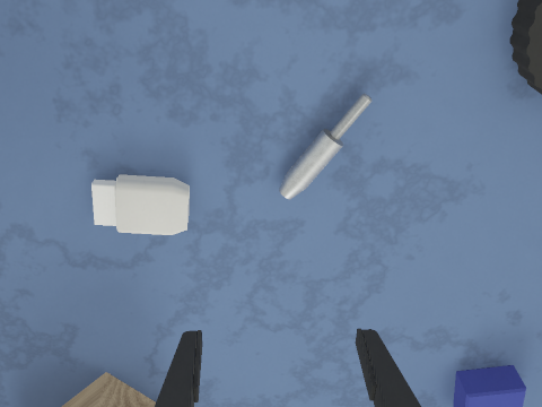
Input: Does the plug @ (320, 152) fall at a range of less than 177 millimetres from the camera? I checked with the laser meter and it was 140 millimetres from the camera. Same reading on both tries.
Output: yes
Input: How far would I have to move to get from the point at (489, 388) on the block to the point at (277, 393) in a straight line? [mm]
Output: 73 millimetres
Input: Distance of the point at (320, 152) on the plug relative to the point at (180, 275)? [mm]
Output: 60 millimetres
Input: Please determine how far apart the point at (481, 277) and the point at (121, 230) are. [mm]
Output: 112 millimetres
